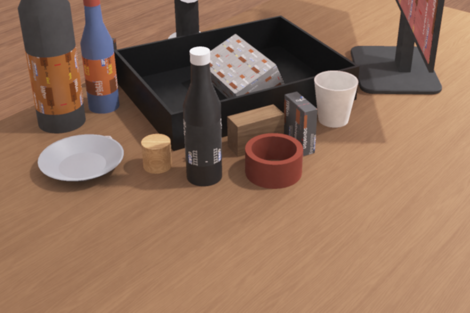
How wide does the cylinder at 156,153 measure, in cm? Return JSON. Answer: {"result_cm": 4.7}
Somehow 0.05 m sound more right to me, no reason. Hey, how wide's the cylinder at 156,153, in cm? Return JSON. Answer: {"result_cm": 4.7}
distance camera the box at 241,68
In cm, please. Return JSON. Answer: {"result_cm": 133.9}
